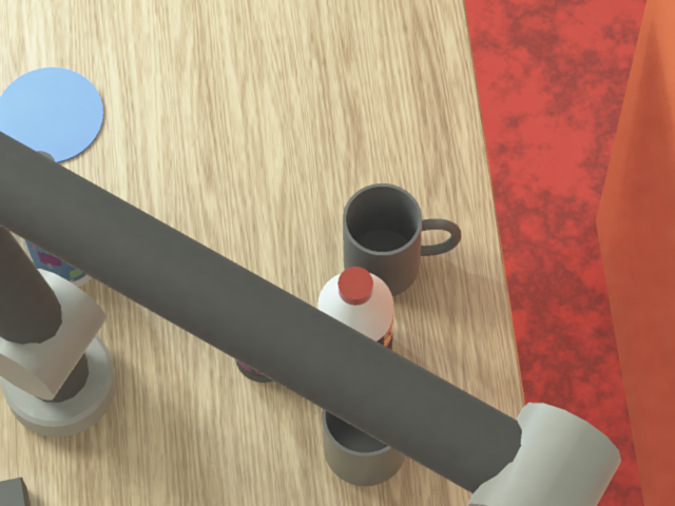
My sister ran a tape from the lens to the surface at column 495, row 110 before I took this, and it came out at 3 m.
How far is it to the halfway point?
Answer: 1.5 m.
